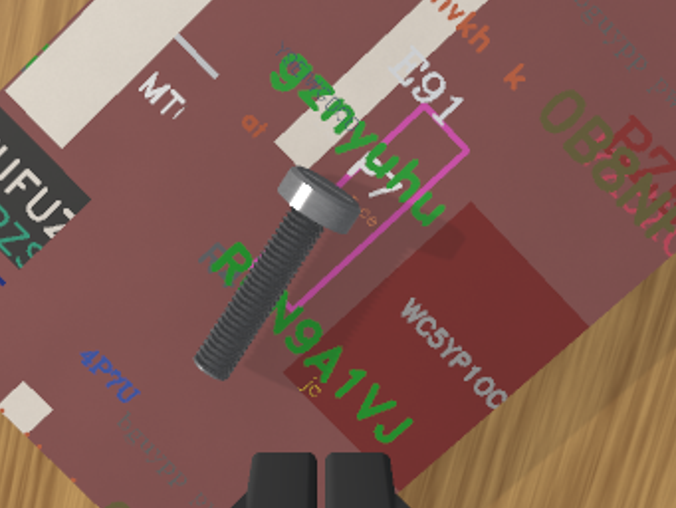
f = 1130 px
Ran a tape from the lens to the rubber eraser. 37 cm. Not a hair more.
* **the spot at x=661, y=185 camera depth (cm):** 27
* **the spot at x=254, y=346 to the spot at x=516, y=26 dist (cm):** 10
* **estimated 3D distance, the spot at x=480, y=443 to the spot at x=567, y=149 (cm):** 8
